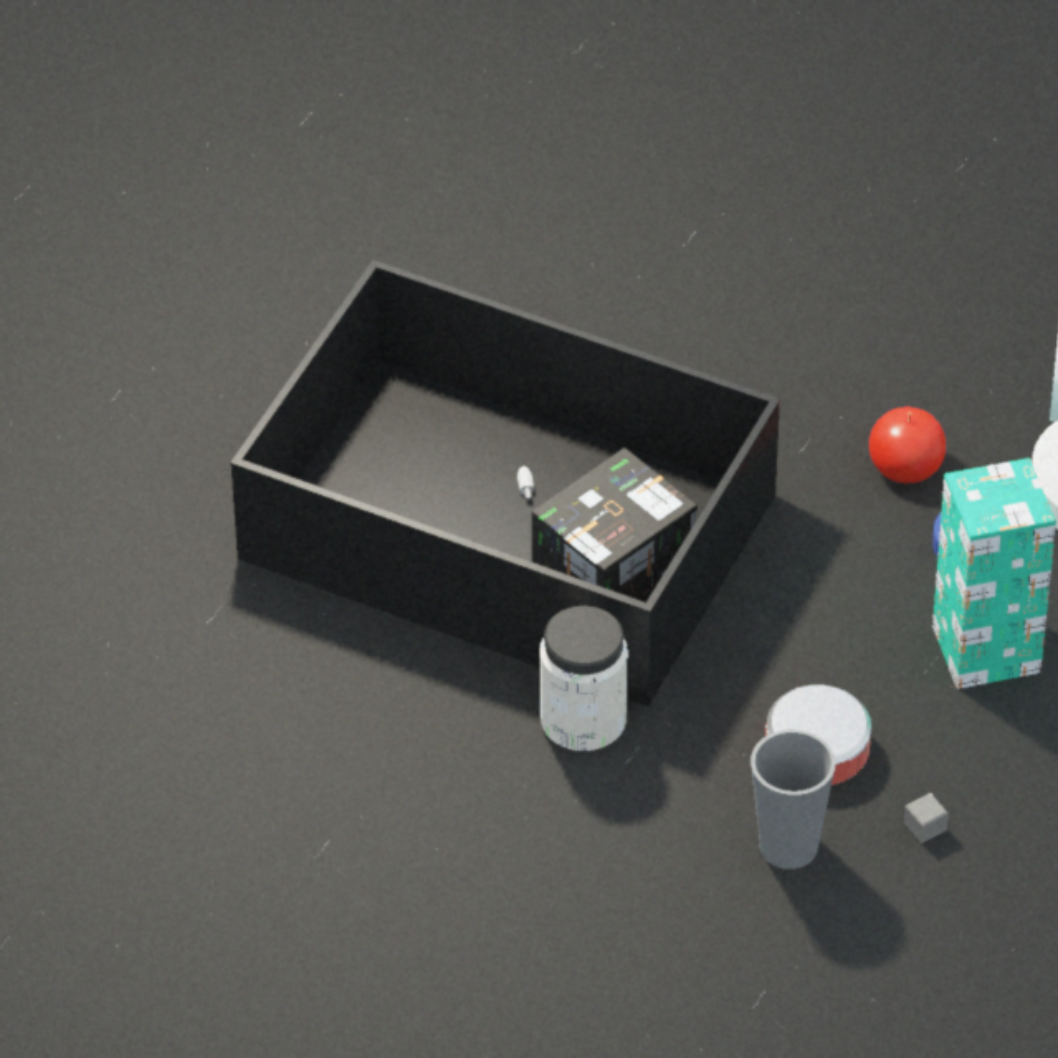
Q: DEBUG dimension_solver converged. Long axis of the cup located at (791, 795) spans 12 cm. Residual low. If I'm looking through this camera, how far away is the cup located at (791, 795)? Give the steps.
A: Actual size ≈ 12.0 cm (your figure)
Edges: (792, 729), (792, 868)
Size in pixels = 868 − 729 = 139 px
Focal length ≈ 5290 px
Depth = focal length × actual size / size in pixels = 5290 × 12.0 / 139 = 456.7 cm
